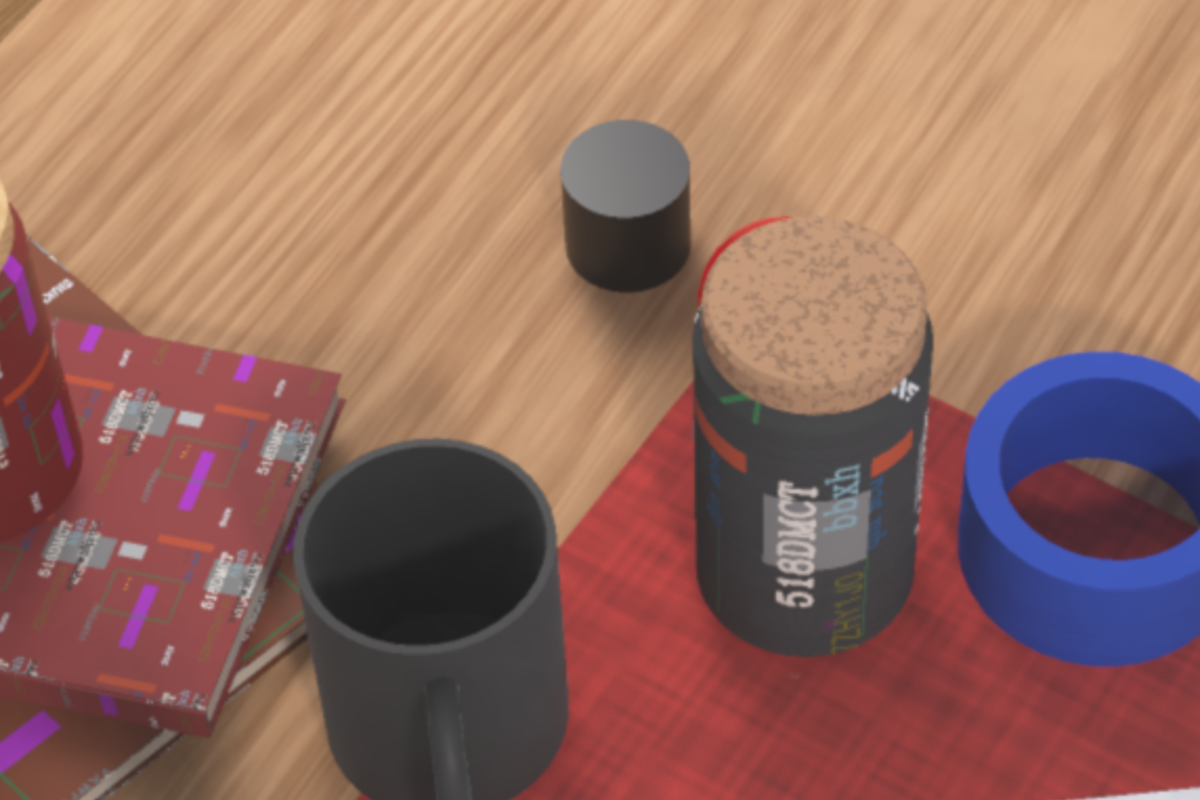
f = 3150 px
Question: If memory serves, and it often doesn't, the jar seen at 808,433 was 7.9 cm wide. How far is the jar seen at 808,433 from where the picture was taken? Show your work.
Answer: Real size ≈ 7.2 cm
Edge pixels: (695, 436), (924, 436)
Size in the image = 924 - 695 = 229 px
Distance = focal length * real size / size in the image = 3150 * 7.2 / 229 = 99.0 cm
